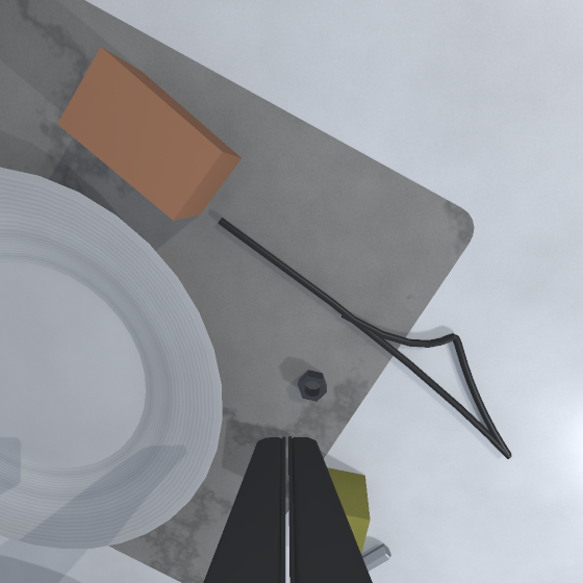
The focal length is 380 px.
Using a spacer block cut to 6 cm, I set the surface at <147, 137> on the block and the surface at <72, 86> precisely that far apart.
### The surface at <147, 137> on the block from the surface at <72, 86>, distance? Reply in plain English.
No need to estimate: it's 6 cm.

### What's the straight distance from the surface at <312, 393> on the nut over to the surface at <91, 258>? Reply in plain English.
It comes to 12.2 cm.

